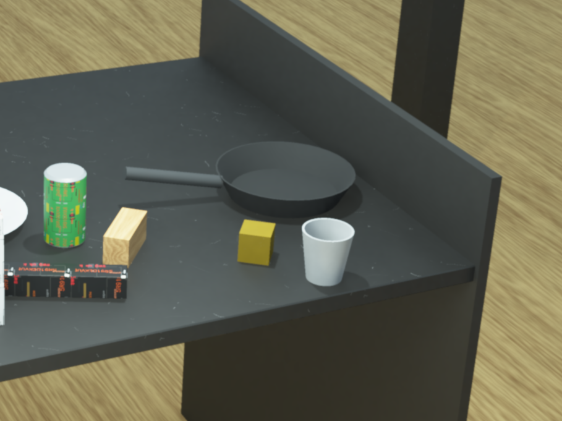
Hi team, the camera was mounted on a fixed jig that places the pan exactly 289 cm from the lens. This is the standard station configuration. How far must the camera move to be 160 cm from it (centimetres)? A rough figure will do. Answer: 129 cm.
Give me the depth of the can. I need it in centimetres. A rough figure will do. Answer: 257 cm.
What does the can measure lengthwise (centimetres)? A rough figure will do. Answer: 14 cm.
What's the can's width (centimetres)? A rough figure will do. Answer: 7 cm.
